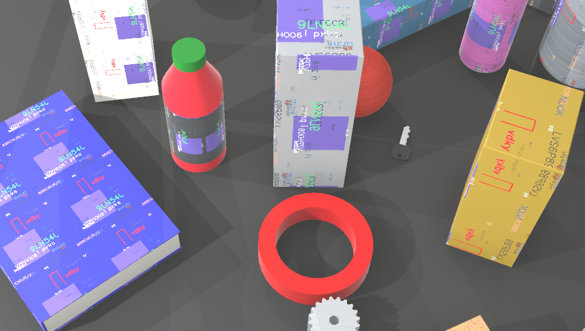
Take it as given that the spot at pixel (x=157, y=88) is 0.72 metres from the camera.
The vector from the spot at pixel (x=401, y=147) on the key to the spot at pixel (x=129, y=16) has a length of 0.25 metres.
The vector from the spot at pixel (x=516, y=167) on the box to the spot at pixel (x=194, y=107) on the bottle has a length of 0.23 metres.
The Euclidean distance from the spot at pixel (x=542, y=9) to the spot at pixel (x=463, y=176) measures 0.22 metres.
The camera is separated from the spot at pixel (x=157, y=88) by 0.72 metres.
